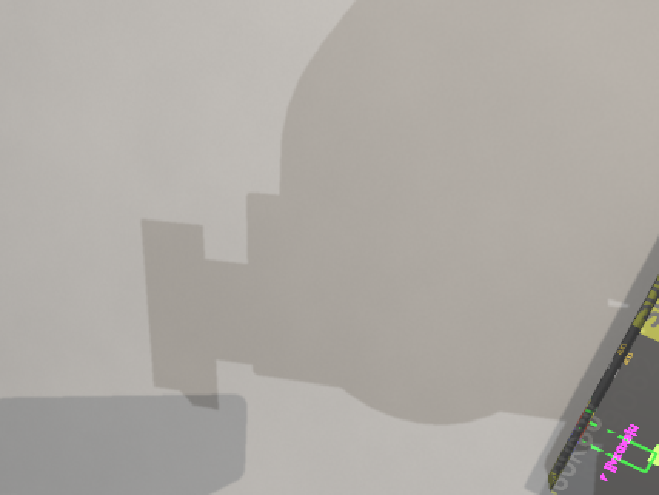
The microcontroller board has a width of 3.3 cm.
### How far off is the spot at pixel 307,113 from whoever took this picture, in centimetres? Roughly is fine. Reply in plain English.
The range from the camera to the spot at pixel 307,113 is 15 cm.

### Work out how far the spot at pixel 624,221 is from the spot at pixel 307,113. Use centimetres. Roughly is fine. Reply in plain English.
The Euclidean distance from the spot at pixel 624,221 to the spot at pixel 307,113 measures 8 cm.

